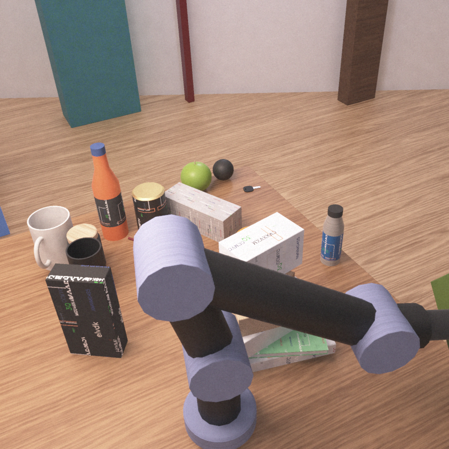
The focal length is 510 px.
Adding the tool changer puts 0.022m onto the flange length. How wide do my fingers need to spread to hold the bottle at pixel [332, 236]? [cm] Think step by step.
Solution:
Distance from the camera ≈ 104.0 cm
Edges: (322, 234), (342, 236)
Span in pixels = √((342 − 322)² + (236 − 234)²) = 20 px
Real span = distance from the camera × span in pixels ÷ focal length = 104.0 × 20 ÷ 510 = 4.1 cm
